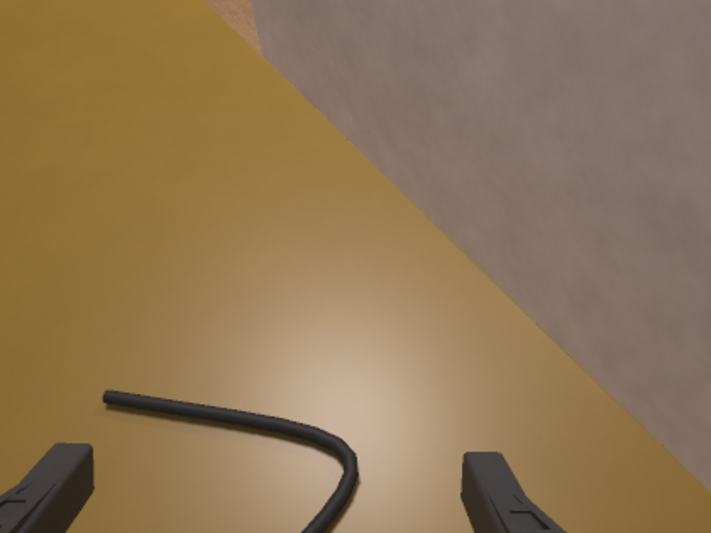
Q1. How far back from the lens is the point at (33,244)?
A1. 15.6 inches

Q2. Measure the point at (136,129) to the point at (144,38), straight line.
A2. 5.3 inches

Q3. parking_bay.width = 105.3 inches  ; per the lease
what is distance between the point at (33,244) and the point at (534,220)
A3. 25.7 inches

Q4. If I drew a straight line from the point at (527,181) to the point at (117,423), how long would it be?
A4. 26 inches

